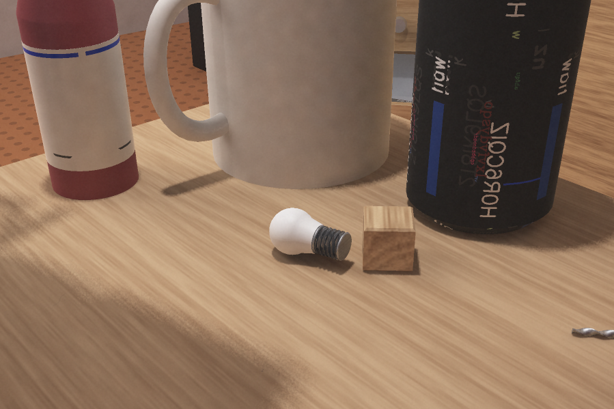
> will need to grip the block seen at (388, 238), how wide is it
Approximately 2 cm
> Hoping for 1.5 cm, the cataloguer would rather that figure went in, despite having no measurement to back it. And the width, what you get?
Approximately 2 cm
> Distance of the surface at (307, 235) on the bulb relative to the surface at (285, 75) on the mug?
Approximately 8 cm
